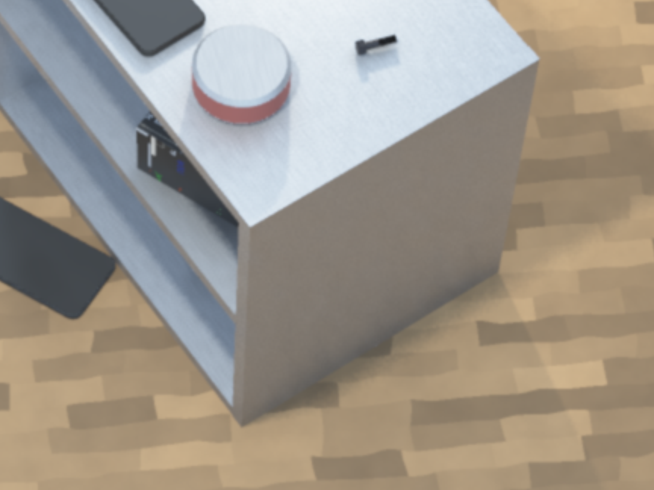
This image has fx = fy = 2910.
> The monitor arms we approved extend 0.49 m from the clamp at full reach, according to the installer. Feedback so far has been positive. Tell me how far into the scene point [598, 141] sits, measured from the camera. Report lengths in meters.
Approx. 2.94 m
